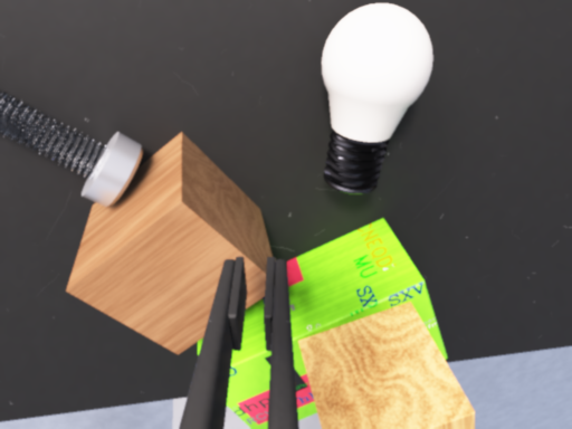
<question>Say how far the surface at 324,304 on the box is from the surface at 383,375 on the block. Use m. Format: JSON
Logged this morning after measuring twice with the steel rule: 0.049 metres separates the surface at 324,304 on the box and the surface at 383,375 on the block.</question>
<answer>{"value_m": 0.049}</answer>
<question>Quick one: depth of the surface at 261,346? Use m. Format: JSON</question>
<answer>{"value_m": 0.222}</answer>
